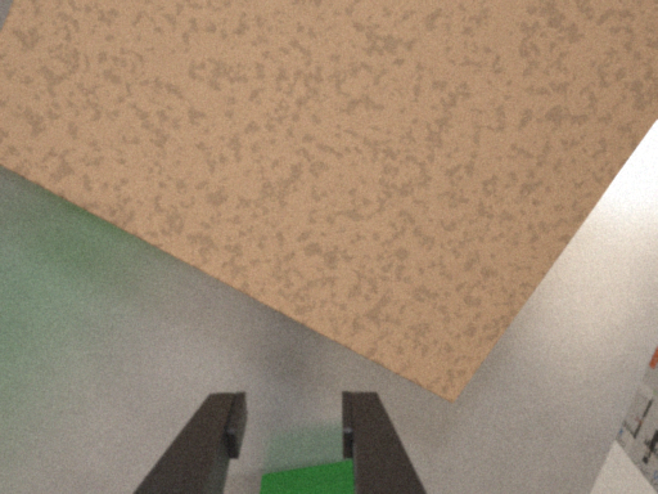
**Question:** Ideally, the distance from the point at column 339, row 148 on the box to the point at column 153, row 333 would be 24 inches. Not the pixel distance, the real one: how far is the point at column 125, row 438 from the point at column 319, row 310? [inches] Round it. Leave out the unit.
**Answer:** 5

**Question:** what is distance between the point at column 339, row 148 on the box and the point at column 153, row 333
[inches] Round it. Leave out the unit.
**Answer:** 5

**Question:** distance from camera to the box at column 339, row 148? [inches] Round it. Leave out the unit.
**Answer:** 10

